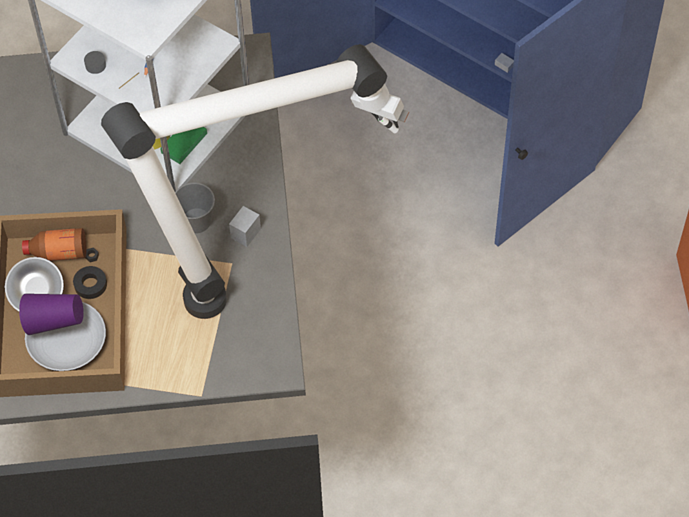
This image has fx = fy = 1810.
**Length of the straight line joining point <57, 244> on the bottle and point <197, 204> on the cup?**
Roughly 0.31 metres

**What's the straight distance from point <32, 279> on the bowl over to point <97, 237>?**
Roughly 0.18 metres

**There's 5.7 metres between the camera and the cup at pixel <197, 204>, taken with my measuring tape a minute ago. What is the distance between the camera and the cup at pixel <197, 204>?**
5.7 metres

